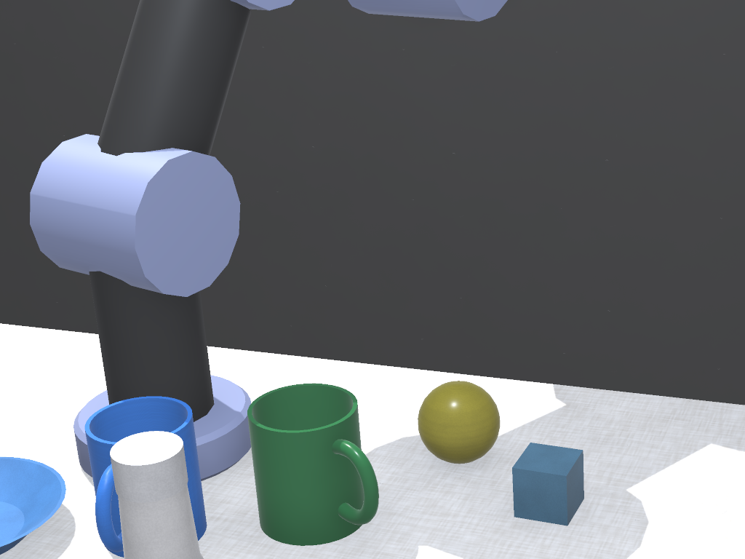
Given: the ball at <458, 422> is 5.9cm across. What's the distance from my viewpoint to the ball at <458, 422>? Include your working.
True span ≈ 5.9 cm (your figure)
Edge pixels: (429, 451), (488, 393)
Span in pixels = √((488 − 429)² + (451 − 393)²) = 83 px
Focal length ≈ 1400 px
Distance = focal length × true span ÷ span in pixels = 1400 × 5.9 ÷ 83 = 99.5 cm
